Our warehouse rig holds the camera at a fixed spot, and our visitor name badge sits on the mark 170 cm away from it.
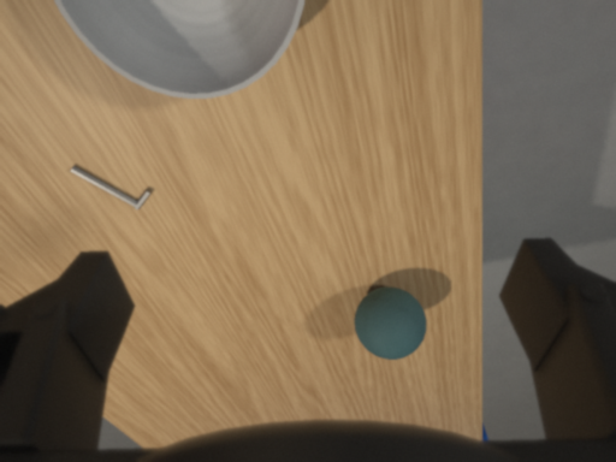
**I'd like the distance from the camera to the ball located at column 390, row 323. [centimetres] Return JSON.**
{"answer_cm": 36.3}

